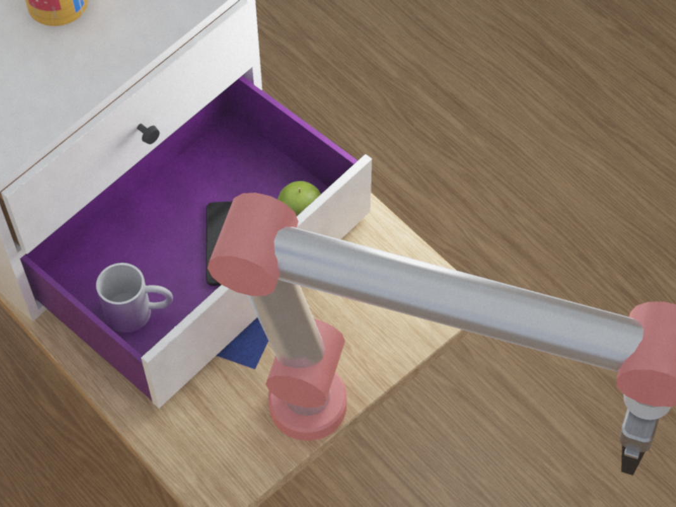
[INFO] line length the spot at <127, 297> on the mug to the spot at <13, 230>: 0.23 m
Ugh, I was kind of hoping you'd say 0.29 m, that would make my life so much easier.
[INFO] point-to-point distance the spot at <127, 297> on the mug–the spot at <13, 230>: 0.23 m
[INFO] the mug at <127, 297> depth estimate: 2.1 m
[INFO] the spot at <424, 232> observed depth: 2.91 m
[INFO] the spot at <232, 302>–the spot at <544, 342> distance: 0.52 m
